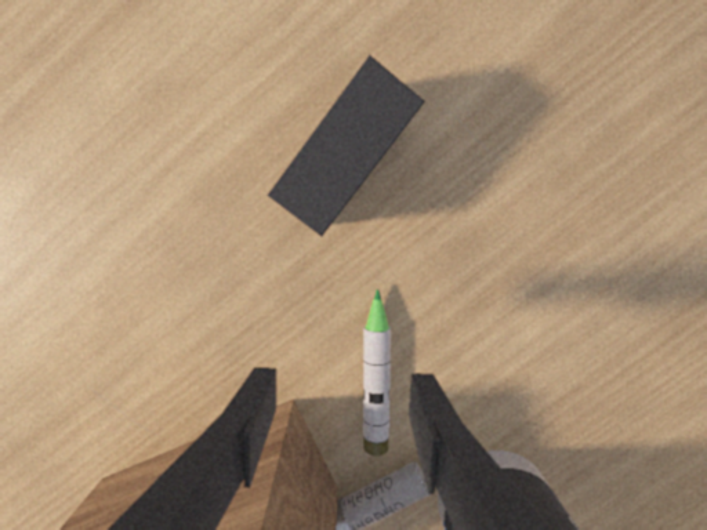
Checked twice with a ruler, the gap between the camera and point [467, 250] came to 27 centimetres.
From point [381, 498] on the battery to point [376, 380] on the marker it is 8.5 centimetres.
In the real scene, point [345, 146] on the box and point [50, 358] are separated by 25 centimetres, point to point.
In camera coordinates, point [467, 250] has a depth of 27 centimetres.
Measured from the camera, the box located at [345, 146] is 19.1 centimetres away.
